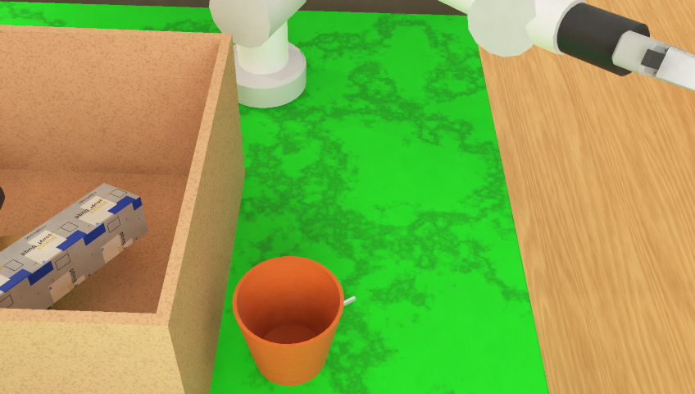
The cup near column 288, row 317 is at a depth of 63 cm.
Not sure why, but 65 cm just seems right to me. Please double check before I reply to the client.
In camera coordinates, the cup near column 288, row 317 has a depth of 63 cm.
